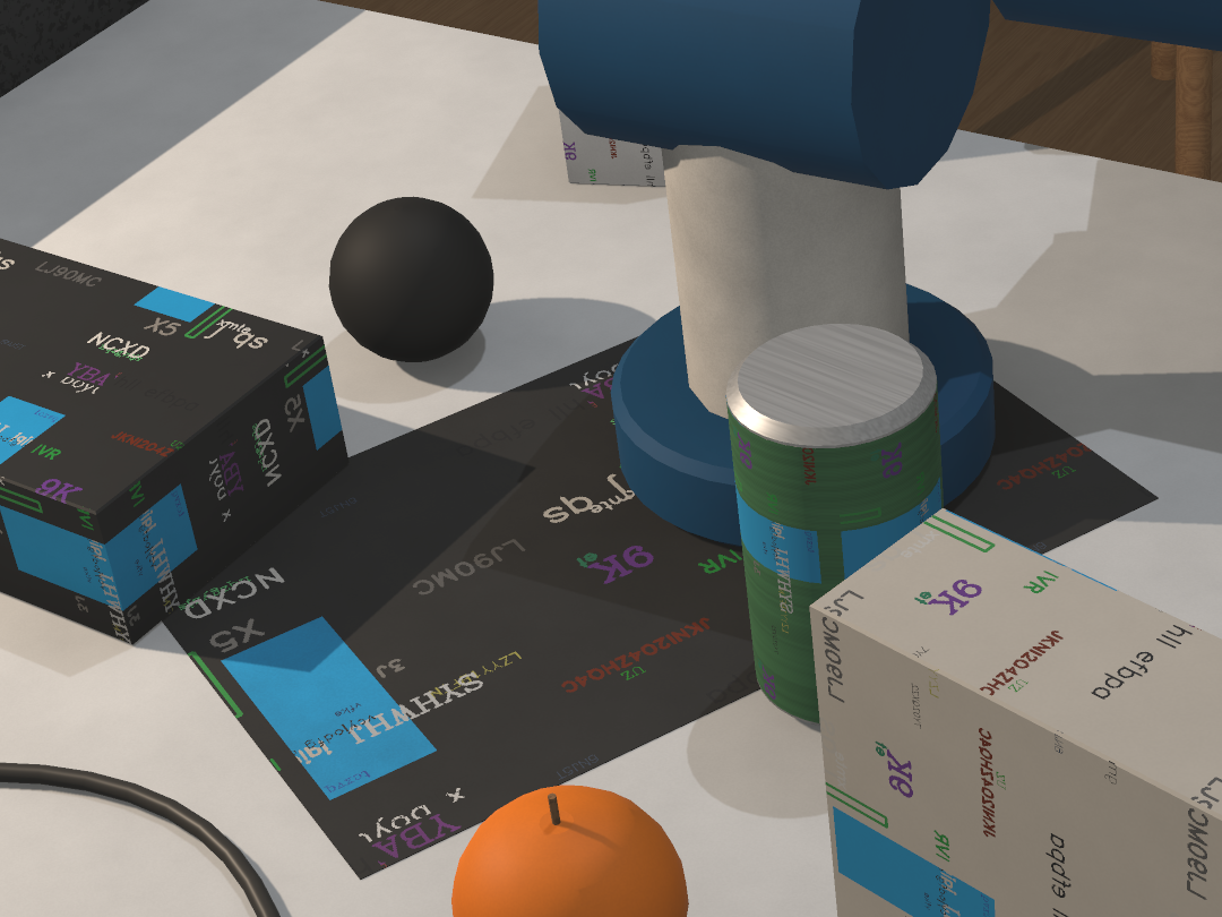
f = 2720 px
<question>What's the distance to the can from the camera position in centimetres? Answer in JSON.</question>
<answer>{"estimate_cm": 83.6}</answer>
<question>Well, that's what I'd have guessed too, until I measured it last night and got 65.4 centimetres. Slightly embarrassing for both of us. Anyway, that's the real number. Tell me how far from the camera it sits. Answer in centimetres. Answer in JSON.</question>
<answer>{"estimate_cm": 65.4}</answer>
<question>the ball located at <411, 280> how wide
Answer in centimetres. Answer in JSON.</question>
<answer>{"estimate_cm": 5.1}</answer>
